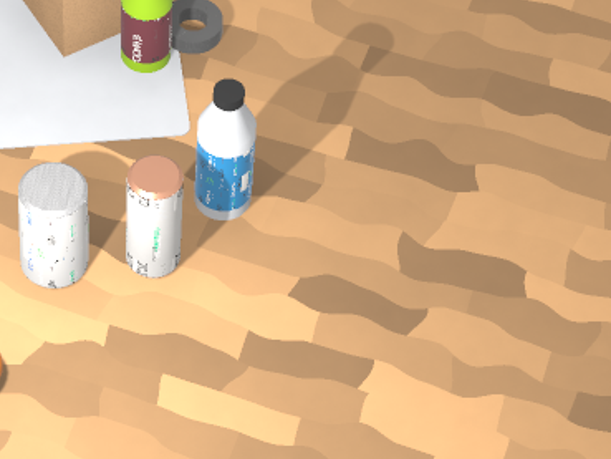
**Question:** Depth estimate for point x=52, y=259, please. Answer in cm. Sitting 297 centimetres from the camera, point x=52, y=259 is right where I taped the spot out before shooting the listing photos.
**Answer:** 297

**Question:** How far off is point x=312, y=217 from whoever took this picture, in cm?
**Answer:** 310

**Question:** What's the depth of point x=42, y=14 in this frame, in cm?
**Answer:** 322

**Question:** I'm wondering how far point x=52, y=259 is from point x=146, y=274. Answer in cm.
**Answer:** 11

